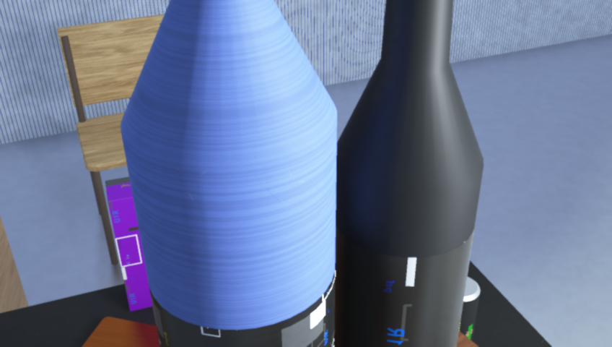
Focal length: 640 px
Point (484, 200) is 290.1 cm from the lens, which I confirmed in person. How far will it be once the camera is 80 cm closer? That comes to 210.1 cm.
